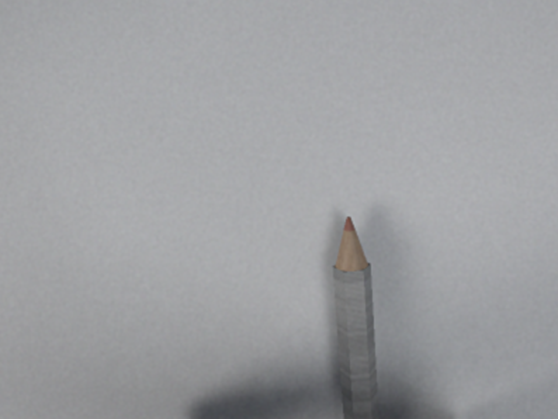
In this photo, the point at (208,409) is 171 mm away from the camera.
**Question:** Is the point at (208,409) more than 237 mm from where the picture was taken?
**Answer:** No

